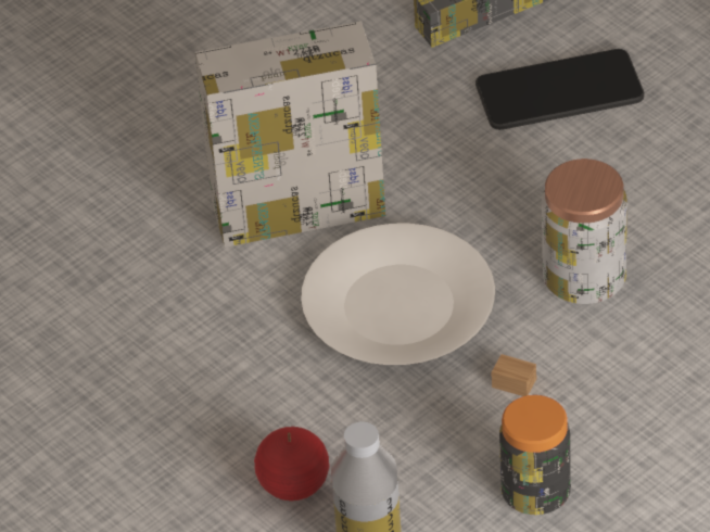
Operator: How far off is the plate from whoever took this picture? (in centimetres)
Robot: ~344 centimeters.
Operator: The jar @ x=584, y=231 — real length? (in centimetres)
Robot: ~14 centimeters.
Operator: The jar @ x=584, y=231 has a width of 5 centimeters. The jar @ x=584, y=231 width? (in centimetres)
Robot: 5 centimeters.
